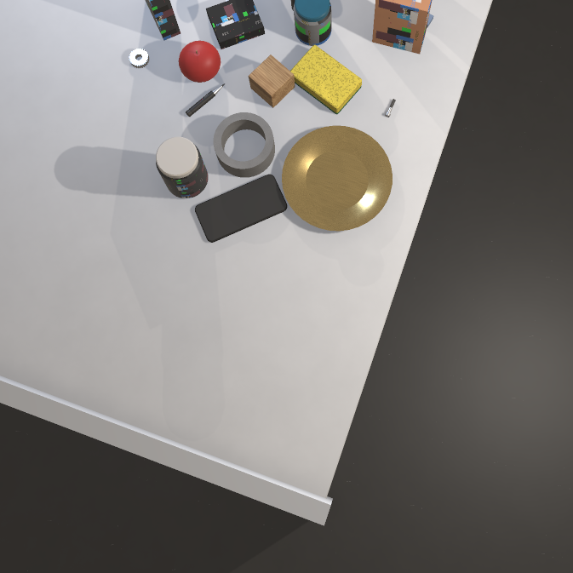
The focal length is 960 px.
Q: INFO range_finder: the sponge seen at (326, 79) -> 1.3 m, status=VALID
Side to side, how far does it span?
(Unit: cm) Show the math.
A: Distance from the camera = 130.0 cm, as given
Endpoints: (312, 96), (338, 62)
Apparent span = sqrt((338 - 312)**2 + (96 - 62)**2) = 43 px
Actual span = distance from the camera * apparent span / focal length = 130.0 * 43 / 960 = 5.8 cm
